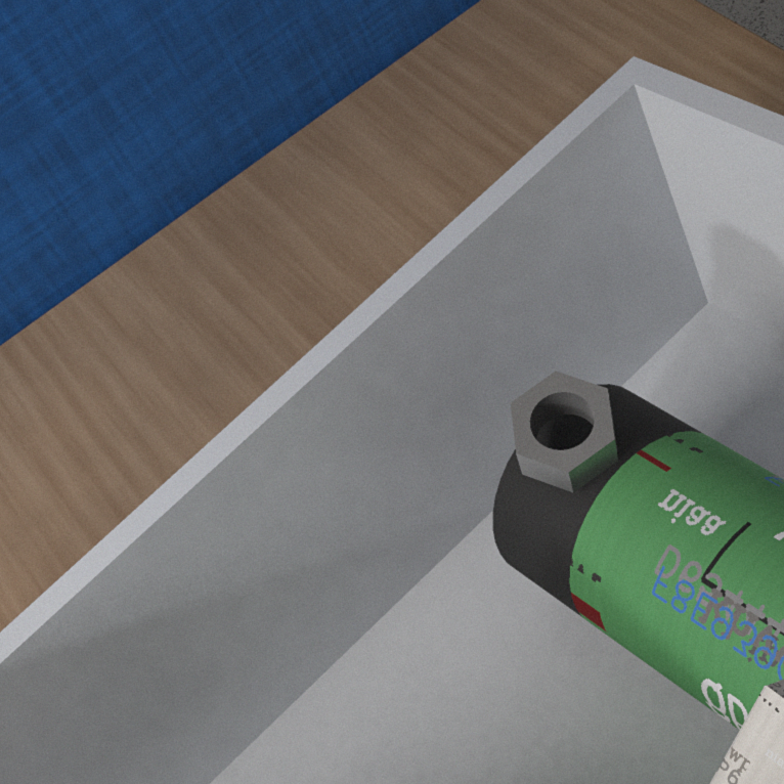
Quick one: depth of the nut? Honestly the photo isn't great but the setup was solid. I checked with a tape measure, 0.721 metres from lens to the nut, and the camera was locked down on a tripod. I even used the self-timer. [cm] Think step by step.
Depth = 72.1 cm (from the question)
There's nothing to calculate: the depth is 72.1 cm.
